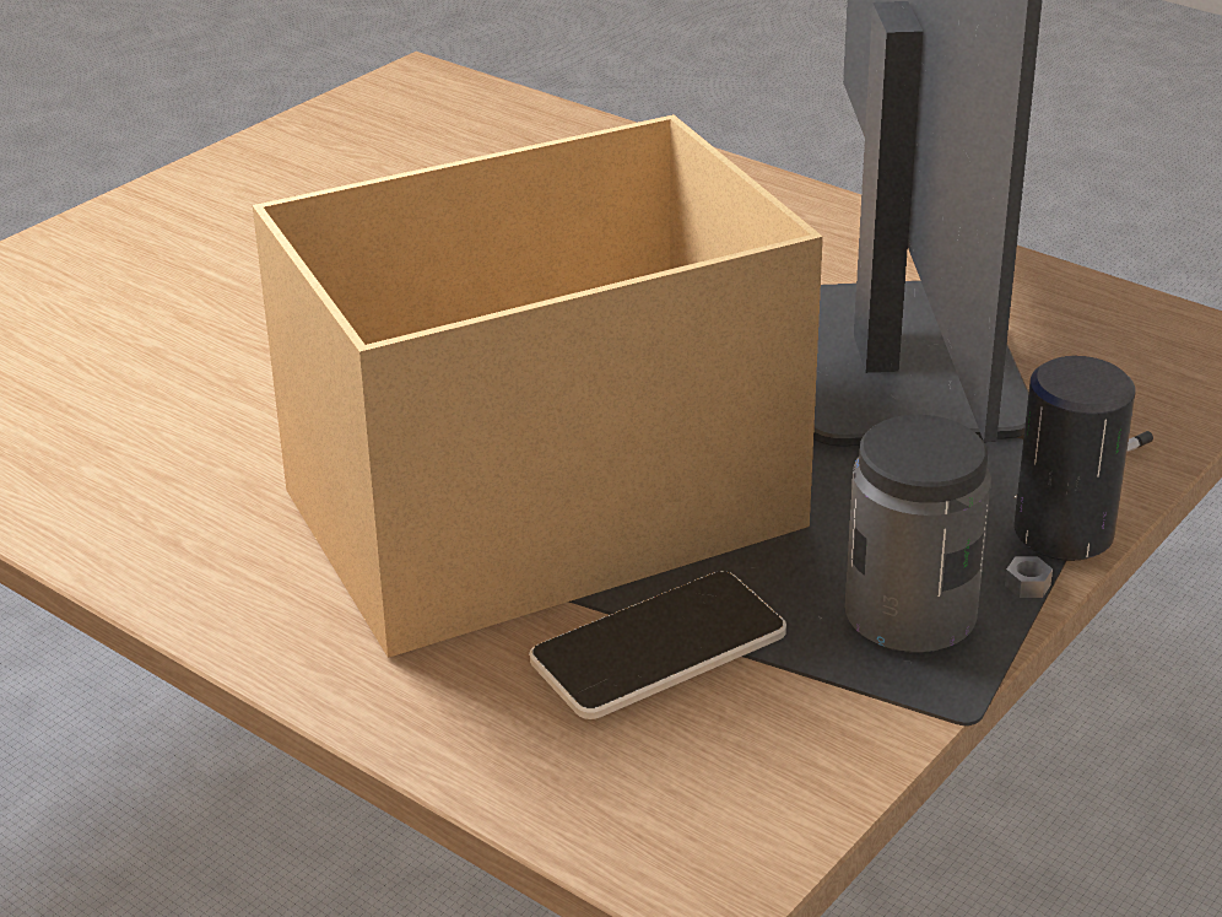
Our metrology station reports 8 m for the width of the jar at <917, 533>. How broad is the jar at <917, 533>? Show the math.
8 m can't be right, so I'll go by the picture.
Distance ≈ 121.3 cm
Edge pixels: (849, 528), (984, 539)
Apparent span = sqrt((984 - 849)^2 + (539 - 528)^2) = 135 px
Focal length ≈ 2020 px
Actual span = distance * apparent span / focal length = 121.3 * 135 / 2020 = 8.1 cm
